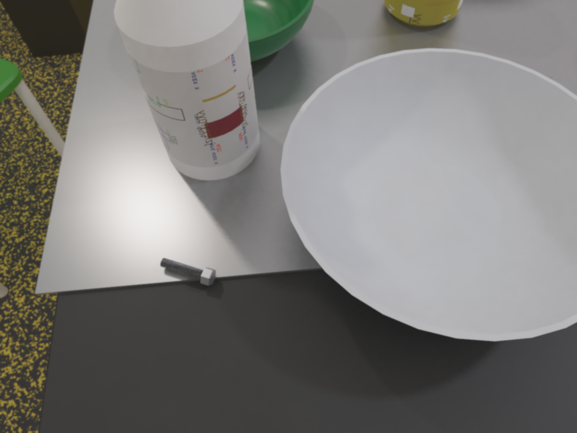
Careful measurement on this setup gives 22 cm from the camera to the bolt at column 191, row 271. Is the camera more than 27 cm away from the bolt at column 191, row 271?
No
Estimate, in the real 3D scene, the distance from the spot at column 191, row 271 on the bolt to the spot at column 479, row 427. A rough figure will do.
14 cm
